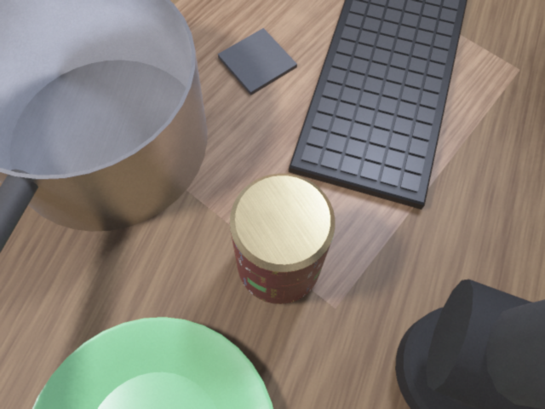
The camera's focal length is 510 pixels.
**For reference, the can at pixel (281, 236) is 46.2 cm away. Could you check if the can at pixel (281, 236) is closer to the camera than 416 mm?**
no

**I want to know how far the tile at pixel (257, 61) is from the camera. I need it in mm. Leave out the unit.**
711

